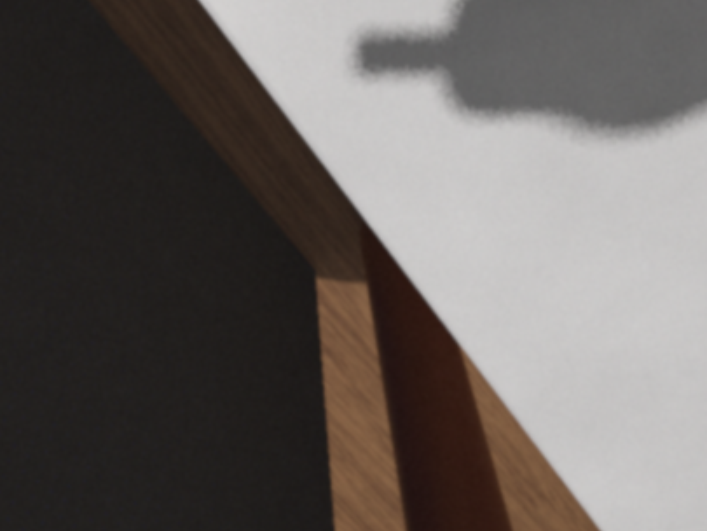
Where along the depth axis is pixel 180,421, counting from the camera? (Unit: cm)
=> Roughly 60.6 cm.
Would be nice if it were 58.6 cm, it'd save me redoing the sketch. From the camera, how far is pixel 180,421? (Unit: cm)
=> It's about 60.6 cm away.
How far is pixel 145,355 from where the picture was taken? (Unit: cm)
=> It's 60.9 cm away.
